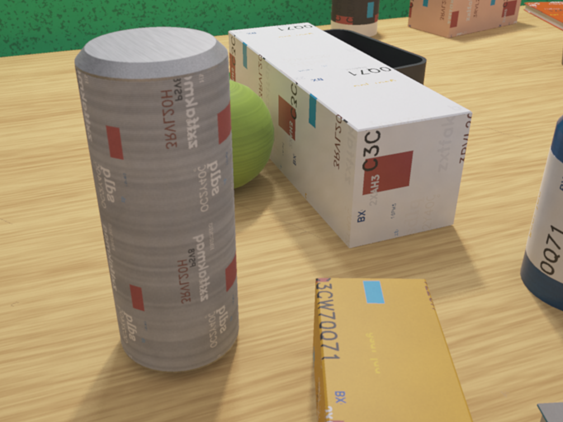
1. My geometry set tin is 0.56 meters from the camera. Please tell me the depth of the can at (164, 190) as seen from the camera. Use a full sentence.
Along the camera's viewing axis, the can at (164, 190) is 0.209 meters out.
